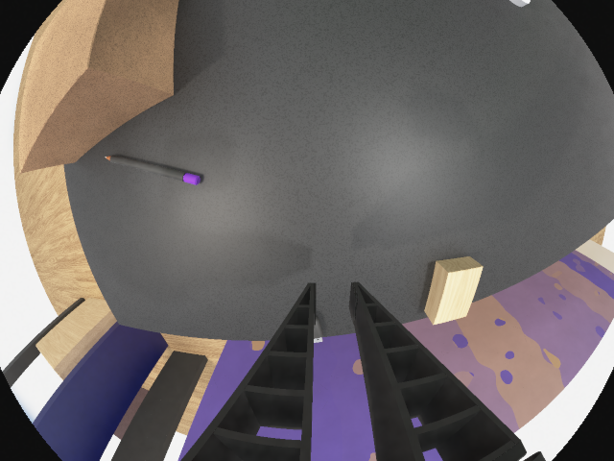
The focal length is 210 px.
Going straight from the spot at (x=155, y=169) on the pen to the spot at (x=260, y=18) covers 153 mm.
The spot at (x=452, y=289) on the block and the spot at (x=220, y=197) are 208 mm apart.
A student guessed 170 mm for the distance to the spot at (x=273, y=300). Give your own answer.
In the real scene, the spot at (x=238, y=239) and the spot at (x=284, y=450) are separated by 150 mm, point to point.
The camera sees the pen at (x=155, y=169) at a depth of 138 mm.
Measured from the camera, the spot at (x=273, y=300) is 180 mm away.
